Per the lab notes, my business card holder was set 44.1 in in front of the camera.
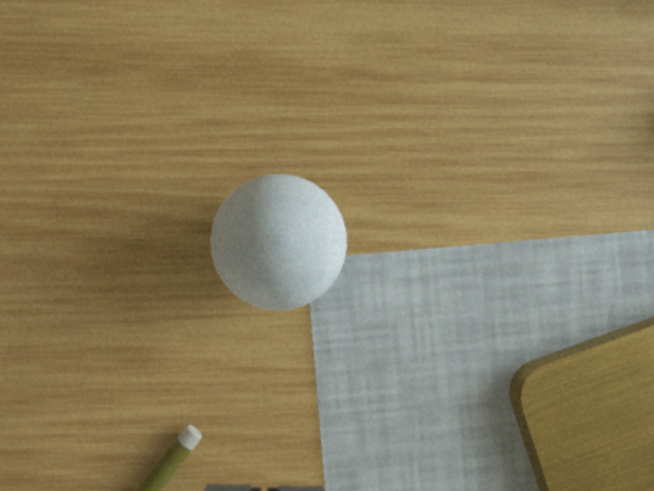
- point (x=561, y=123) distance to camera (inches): 14.2
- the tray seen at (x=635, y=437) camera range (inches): 14.2
